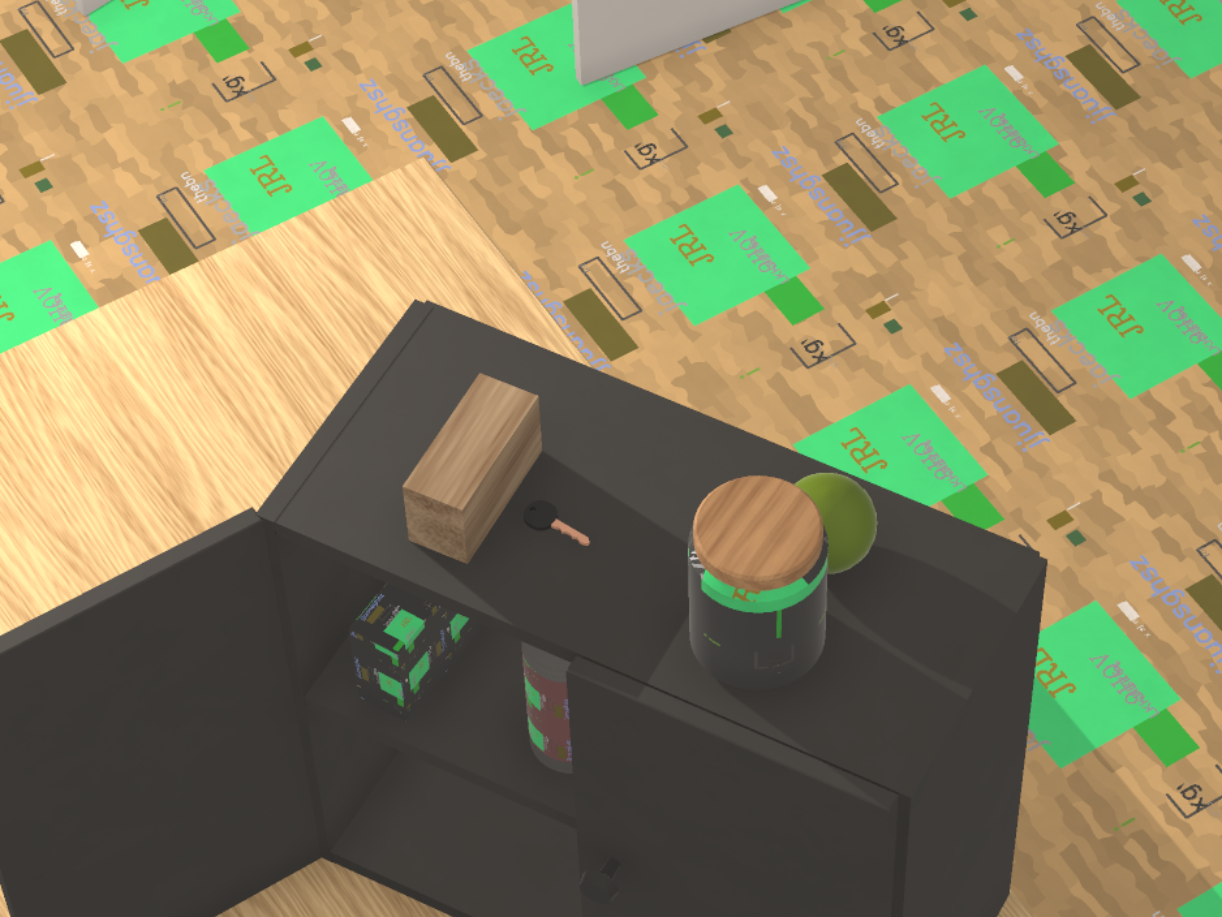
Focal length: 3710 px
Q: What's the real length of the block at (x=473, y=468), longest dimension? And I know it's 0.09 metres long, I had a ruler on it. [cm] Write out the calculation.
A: Actual size = 9.0 cm (from the question)
No estimate is needed, so the answer is 9.0 cm.
